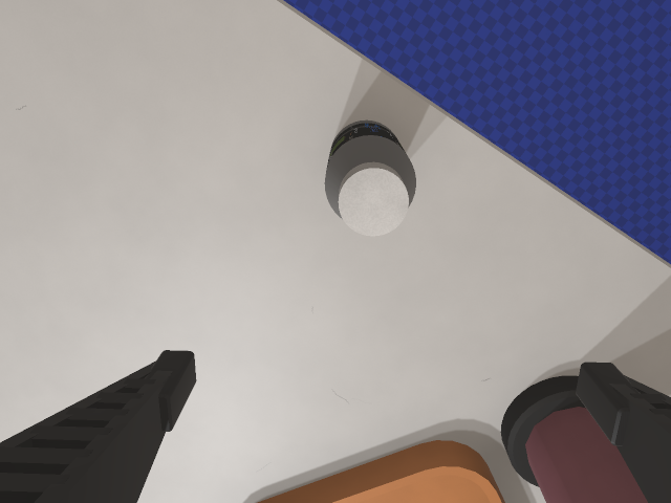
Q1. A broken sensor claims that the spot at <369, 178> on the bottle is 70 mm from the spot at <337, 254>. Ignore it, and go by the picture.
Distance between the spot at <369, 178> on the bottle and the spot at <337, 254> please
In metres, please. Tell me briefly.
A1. It's about 0.135 metres.

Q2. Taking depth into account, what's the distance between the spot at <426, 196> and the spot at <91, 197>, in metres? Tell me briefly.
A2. The distance is about 0.216 metres.

